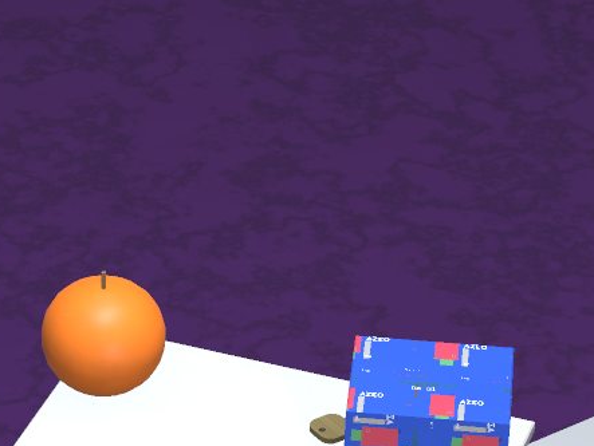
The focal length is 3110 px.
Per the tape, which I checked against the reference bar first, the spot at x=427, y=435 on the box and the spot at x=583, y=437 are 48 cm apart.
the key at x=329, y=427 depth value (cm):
167
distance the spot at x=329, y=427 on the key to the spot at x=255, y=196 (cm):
186
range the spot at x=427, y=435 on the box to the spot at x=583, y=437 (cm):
48
